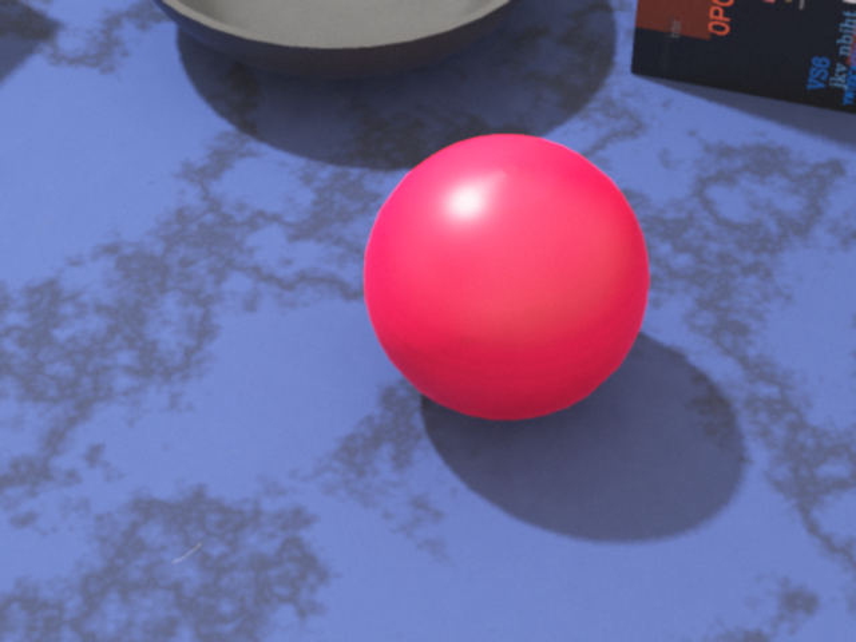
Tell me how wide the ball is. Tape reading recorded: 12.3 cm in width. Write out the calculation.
Actual size = 12.3 cm (from the question)
There's nothing to calculate: the width is 12.3 cm.
